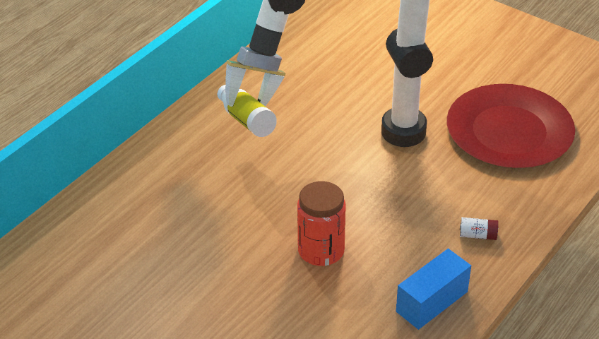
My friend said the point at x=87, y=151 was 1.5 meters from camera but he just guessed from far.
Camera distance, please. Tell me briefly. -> That's 2.02 meters.
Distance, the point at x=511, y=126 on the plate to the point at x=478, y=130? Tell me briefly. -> Close to 0.06 meters.
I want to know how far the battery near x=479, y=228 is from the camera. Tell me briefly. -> It's 1.89 meters away.
